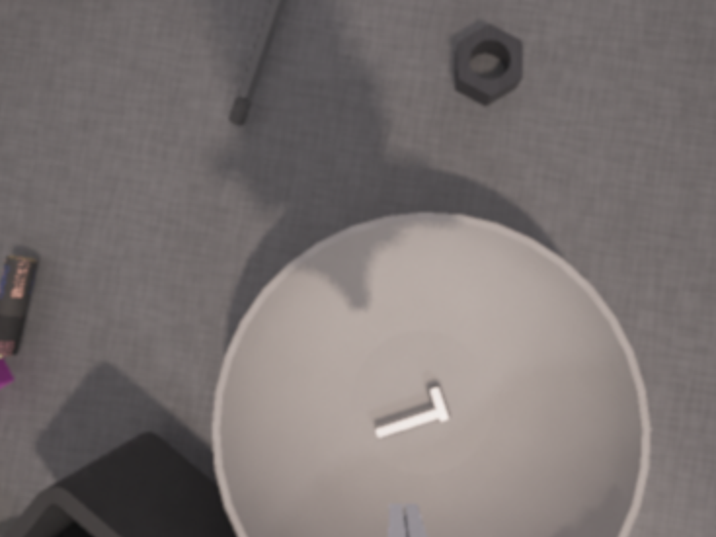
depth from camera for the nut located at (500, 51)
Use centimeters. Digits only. 27.1
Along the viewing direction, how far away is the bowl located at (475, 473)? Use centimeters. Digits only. 27
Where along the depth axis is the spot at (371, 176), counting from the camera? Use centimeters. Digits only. 28.3
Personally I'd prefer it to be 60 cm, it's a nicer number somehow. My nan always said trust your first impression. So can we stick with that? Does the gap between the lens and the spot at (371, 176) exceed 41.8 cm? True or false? false
